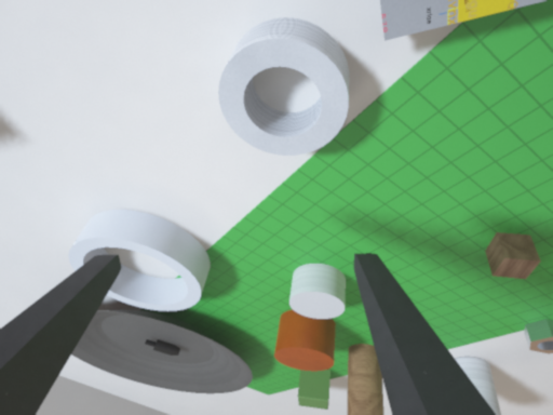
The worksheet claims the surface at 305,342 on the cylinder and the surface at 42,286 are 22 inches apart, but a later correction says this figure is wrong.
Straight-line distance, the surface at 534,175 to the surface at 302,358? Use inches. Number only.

8.5

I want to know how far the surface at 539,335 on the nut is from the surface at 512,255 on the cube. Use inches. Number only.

4.5

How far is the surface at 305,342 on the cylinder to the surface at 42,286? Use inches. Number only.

10.4

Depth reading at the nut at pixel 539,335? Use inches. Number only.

10.4

